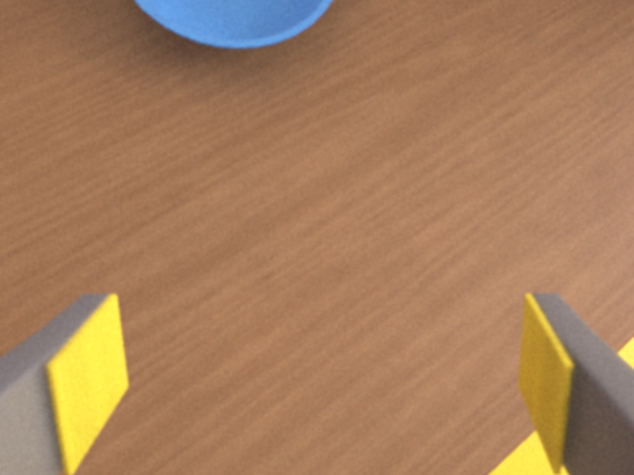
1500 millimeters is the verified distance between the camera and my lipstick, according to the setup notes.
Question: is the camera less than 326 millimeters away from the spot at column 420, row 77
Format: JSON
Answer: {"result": true}

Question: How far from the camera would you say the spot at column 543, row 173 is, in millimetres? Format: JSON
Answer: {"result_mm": 258}

